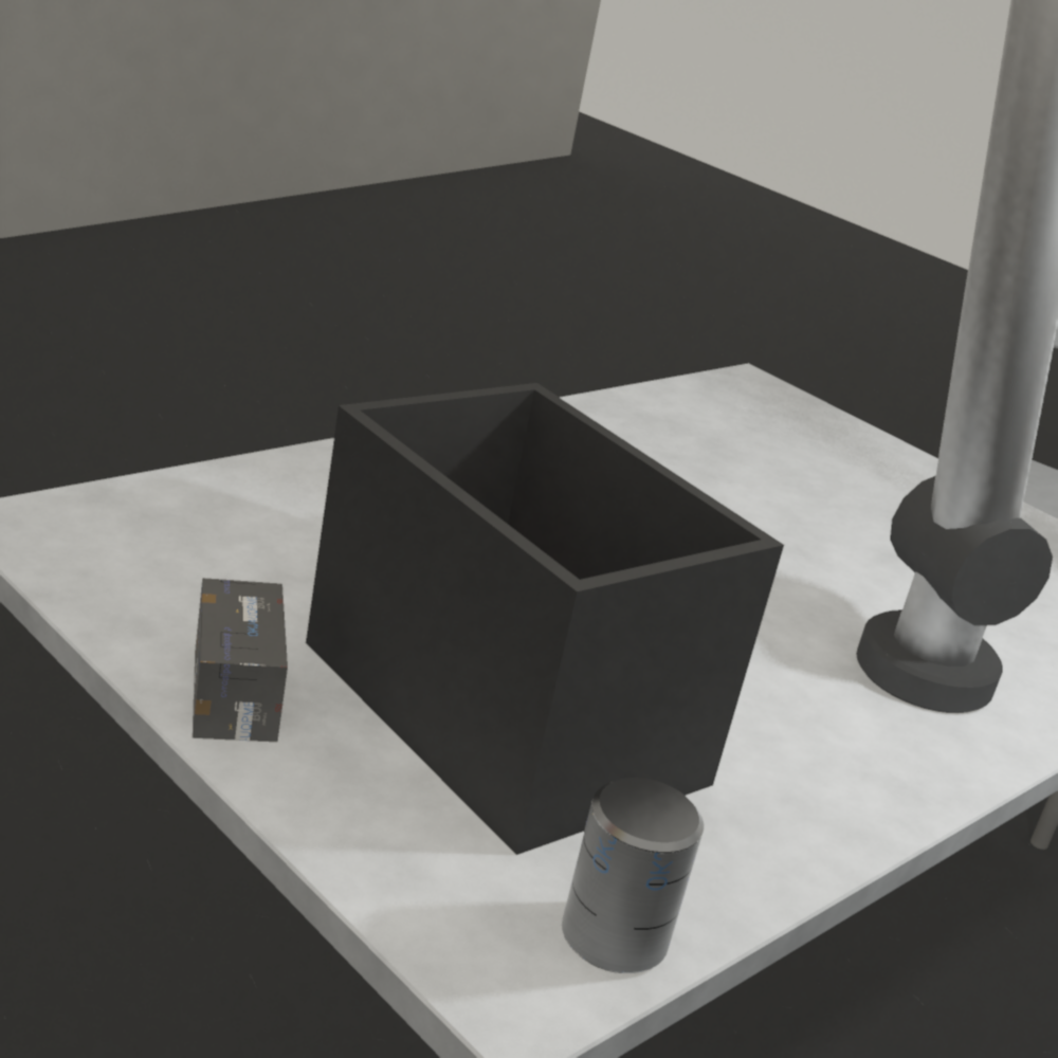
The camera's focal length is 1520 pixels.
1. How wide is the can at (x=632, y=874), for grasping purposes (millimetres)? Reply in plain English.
Edge to edge, the can at (x=632, y=874) spans 73 mm.
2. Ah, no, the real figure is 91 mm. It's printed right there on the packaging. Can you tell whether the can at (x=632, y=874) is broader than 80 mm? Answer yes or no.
yes
